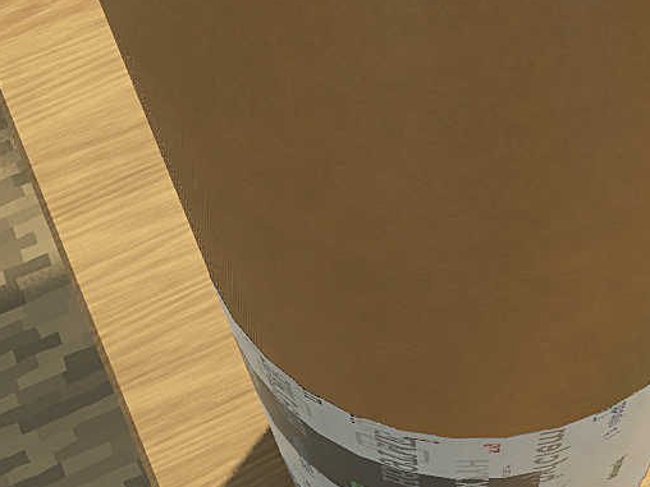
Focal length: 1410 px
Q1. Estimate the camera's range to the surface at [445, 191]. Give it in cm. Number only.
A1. 13.1

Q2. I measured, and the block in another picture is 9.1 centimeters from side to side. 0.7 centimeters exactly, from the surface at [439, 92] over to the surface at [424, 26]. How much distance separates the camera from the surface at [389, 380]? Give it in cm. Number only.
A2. 19.1

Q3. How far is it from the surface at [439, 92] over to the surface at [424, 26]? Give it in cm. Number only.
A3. 0.7

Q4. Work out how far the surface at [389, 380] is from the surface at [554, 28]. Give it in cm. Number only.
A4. 7.7

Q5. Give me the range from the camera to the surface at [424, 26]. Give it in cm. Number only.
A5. 12.5

